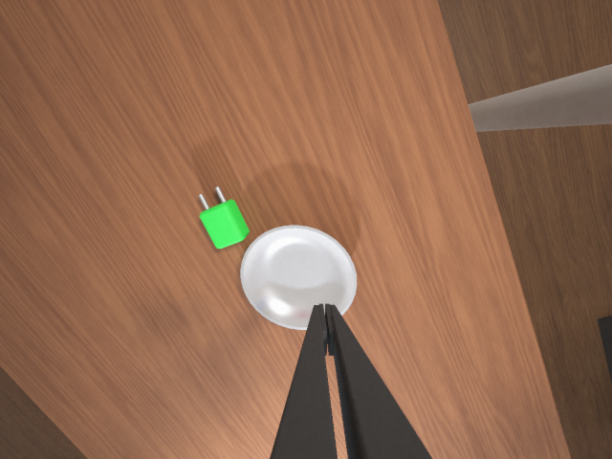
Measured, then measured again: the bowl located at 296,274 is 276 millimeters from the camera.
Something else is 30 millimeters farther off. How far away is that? 306 millimeters
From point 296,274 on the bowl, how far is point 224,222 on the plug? approximately 91 millimeters
